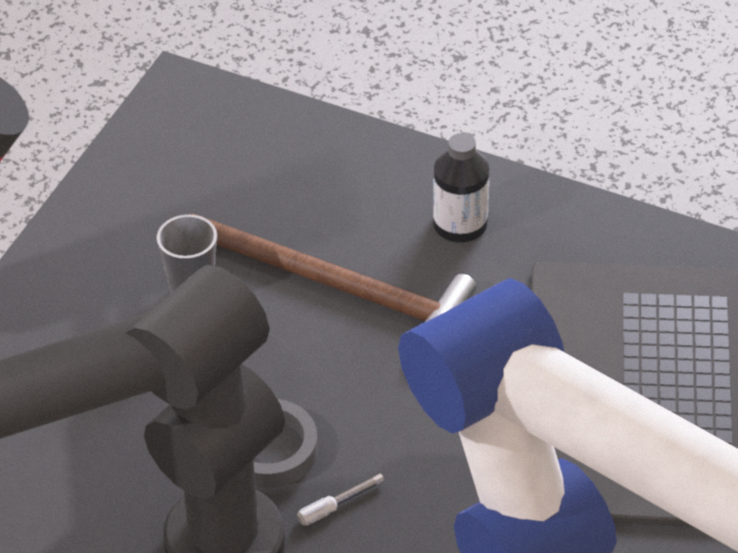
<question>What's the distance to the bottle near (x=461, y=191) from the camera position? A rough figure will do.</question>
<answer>Roughly 2.8 metres.</answer>
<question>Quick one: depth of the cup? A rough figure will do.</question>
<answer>Roughly 2.8 metres.</answer>
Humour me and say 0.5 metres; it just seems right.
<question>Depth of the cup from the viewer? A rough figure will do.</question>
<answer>Roughly 2.8 metres.</answer>
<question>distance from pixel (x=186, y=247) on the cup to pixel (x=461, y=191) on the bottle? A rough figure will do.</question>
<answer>Roughly 0.3 metres.</answer>
